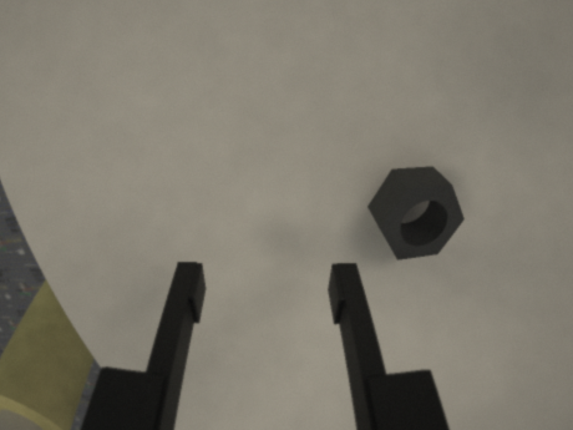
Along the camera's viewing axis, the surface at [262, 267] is 6 in out.
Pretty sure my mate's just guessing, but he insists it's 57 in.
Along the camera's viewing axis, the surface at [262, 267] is 6 in out.
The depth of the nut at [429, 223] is 5.4 in.
